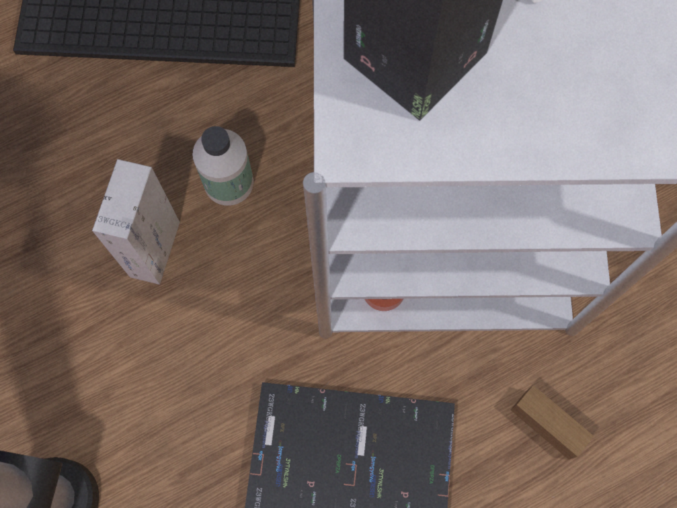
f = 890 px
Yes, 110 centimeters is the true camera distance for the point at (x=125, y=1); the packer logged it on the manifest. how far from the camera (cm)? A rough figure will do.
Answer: 110 centimeters
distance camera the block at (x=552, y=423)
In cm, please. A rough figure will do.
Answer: around 92 centimeters
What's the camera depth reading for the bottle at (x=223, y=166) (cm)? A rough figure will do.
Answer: around 95 centimeters
